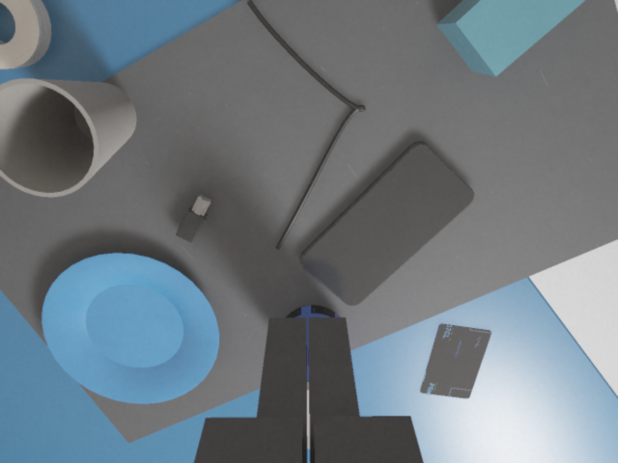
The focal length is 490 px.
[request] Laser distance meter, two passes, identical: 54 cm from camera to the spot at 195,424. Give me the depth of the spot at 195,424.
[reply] 54 cm
